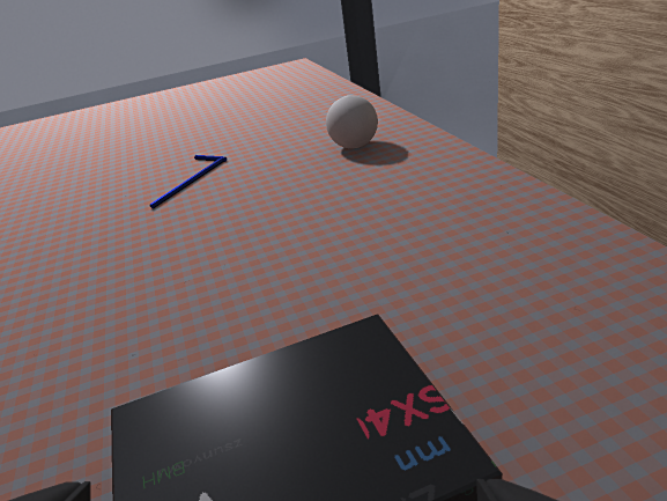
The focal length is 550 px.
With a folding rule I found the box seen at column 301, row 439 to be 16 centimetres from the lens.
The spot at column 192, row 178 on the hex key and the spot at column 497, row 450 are 30 centimetres apart.
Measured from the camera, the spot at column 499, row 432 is 18 centimetres away.
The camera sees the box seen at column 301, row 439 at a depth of 16 centimetres.
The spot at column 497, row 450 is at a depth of 17 centimetres.
